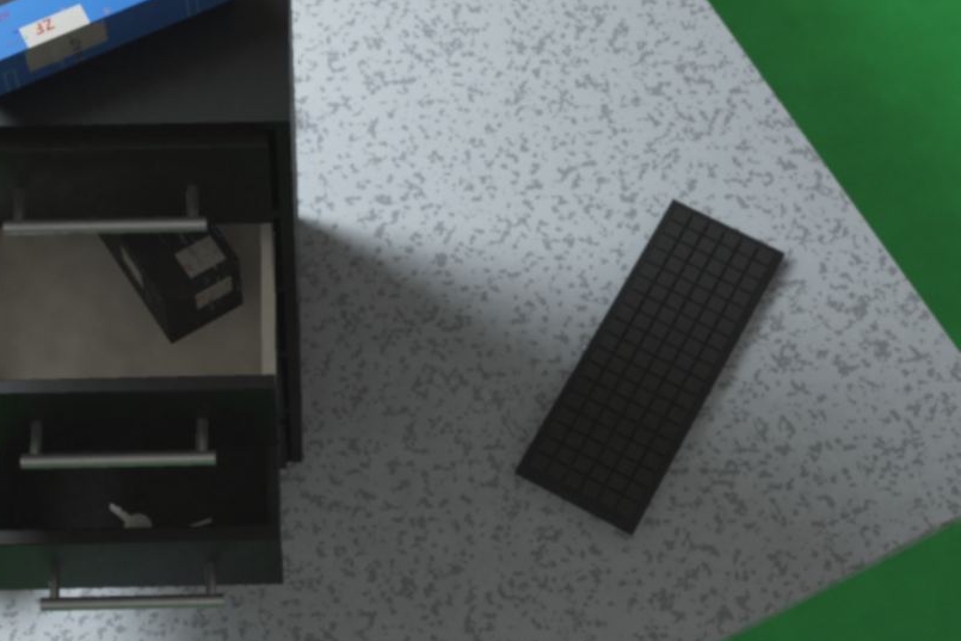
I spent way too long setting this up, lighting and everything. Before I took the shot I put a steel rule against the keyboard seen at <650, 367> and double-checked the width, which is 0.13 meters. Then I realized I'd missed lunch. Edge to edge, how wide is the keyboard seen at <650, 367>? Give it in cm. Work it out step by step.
Physical size ≈ 13.0 cm (given)
Answer: 13.0 cm
